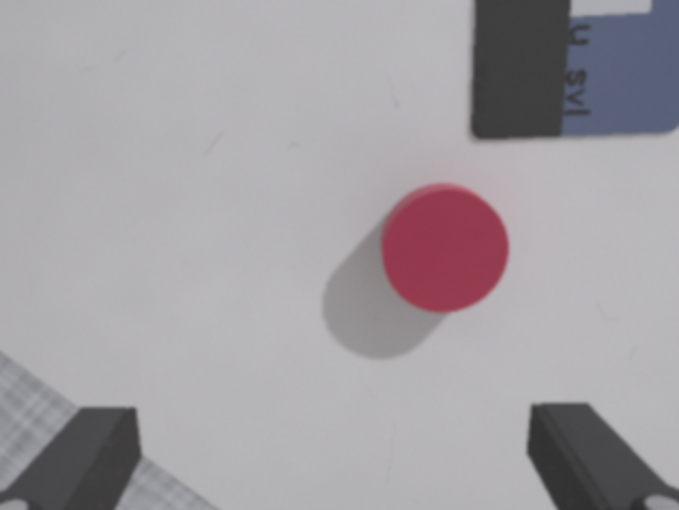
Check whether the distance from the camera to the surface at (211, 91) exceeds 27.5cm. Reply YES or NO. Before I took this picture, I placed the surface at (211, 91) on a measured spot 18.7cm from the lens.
NO
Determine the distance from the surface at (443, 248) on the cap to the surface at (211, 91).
Going straight from the surface at (443, 248) on the cap to the surface at (211, 91) covers 7.4cm.
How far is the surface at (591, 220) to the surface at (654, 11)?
Between the surface at (591, 220) and the surface at (654, 11), the distance is 5.2cm.
